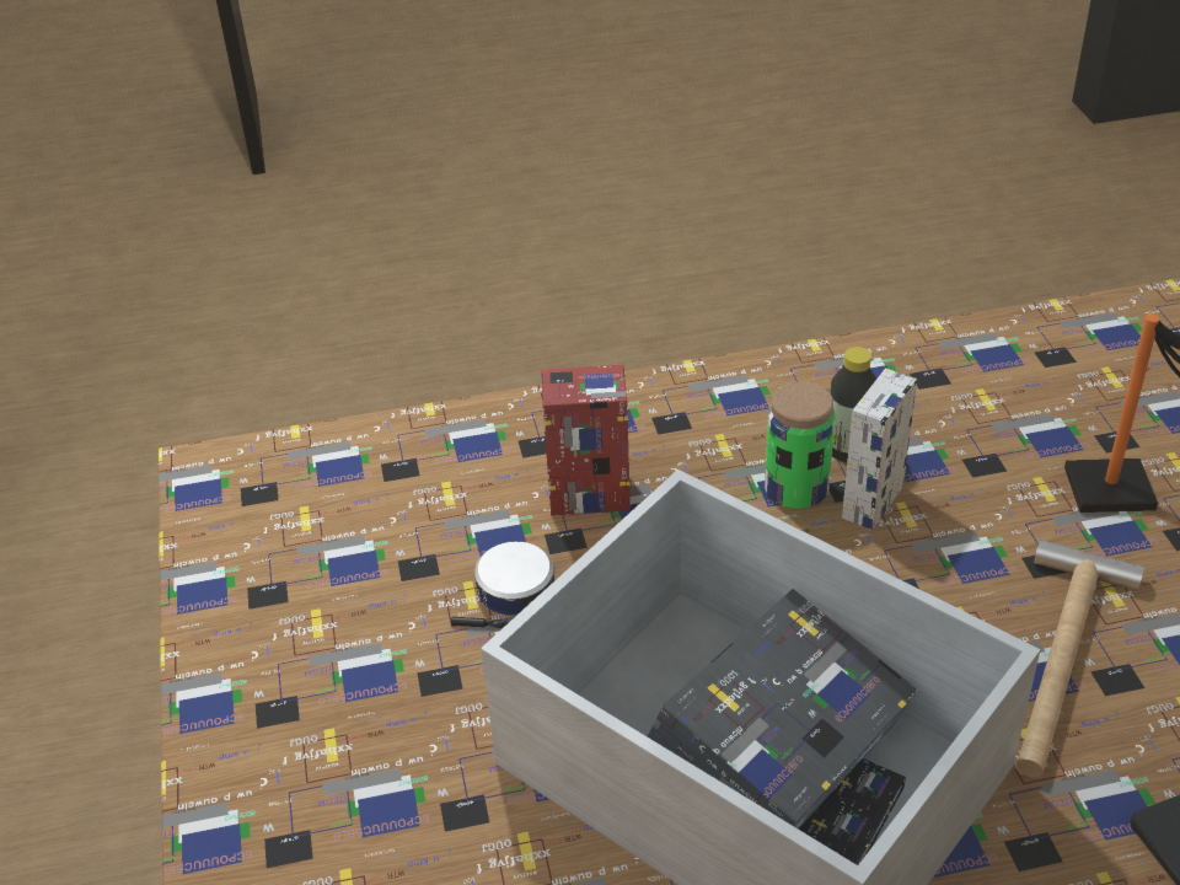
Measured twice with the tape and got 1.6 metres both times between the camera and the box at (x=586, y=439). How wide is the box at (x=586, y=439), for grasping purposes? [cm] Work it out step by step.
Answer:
Distance from the camera = 160.0 cm (your figure)
Opposite edges: (546, 442), (627, 437)
Apparent size = √((627 − 546)² + (442 − 437)²) = 81 px
Focal length ≈ 1540 px
Actual size = distance from the camera × apparent size ÷ focal length = 160.0 × 81 ÷ 1540 = 8.4 cm
